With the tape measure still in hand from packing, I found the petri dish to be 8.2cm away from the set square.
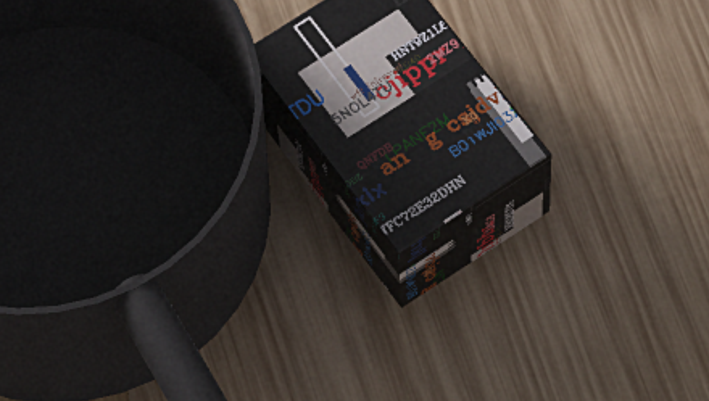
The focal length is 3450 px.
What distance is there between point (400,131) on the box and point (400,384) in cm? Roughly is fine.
approximately 12cm
